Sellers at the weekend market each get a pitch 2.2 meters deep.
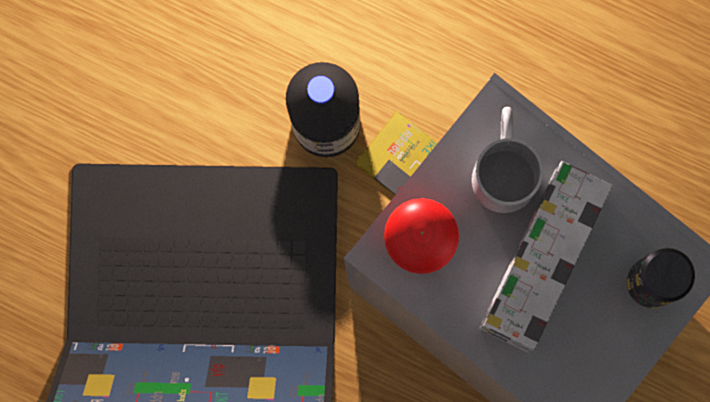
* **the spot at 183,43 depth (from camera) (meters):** 2.91
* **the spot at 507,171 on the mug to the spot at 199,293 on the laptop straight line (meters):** 0.66
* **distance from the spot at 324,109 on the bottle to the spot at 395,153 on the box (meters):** 0.27
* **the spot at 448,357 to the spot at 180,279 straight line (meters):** 0.42
